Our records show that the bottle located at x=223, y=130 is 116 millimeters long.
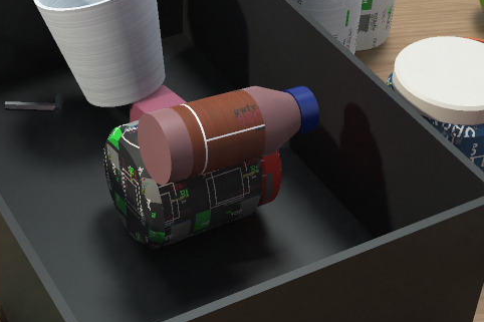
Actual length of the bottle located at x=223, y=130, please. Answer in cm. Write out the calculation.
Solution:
Real size = 11.6 cm (from the question)
Answer: 11.6 cm
